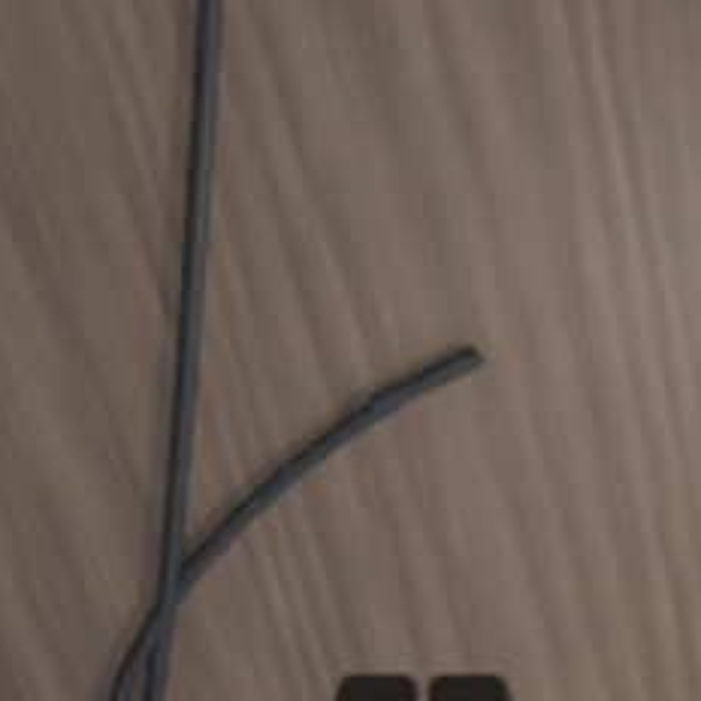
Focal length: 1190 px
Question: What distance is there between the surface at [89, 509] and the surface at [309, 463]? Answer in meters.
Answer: 0.07 m

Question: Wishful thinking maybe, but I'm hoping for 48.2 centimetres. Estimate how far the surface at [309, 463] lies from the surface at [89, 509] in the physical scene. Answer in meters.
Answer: 0.07 m

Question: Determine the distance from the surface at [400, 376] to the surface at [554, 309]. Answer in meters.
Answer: 0.055 m

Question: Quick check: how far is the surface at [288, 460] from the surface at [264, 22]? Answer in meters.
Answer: 0.134 m

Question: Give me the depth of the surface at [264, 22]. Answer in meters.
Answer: 0.341 m

